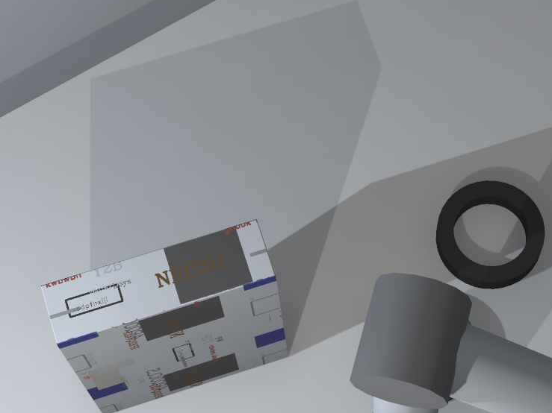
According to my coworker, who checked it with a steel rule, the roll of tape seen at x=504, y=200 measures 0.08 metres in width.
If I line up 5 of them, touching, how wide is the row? 0.4 metres
